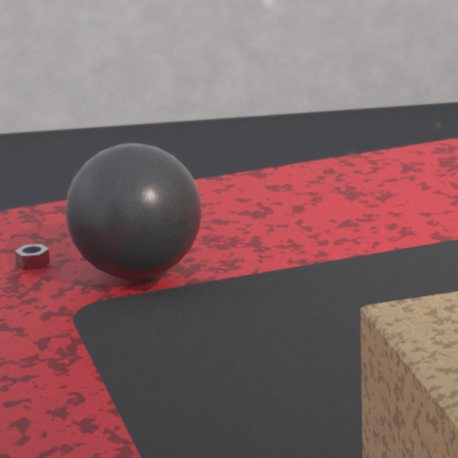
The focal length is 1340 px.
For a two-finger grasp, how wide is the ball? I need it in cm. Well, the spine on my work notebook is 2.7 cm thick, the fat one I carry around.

4.2 cm

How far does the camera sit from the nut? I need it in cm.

44 cm

